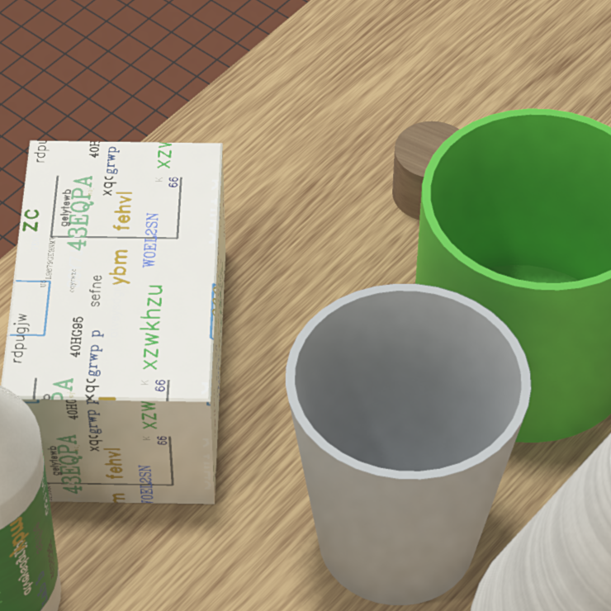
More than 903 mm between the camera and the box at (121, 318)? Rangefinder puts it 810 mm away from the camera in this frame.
no
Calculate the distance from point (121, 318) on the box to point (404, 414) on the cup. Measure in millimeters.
It comes to 105 mm.
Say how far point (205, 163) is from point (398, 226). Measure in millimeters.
101 mm
